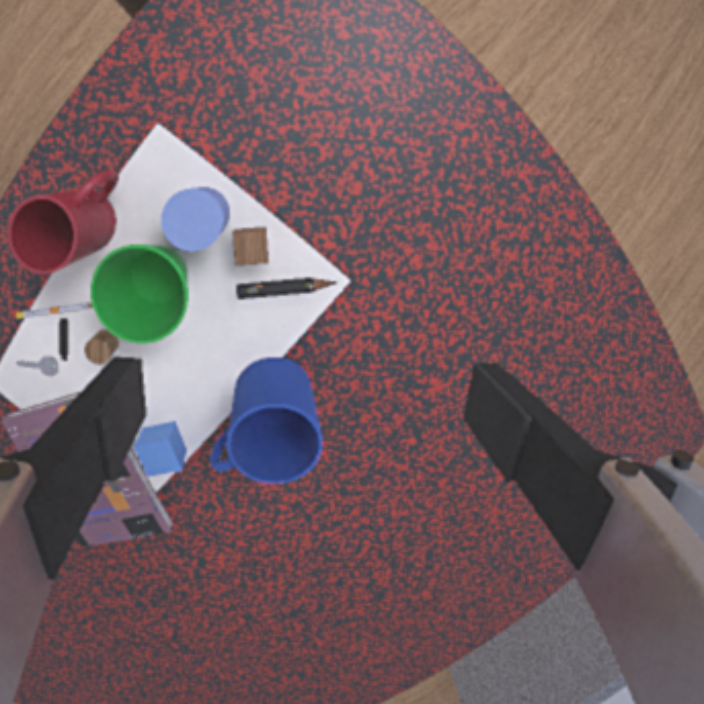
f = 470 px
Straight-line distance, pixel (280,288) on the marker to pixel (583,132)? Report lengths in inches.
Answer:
56.6 in.
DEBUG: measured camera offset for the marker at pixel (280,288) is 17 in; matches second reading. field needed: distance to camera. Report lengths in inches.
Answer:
17 in.
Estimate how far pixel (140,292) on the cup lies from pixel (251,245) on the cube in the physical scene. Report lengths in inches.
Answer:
4.9 in.
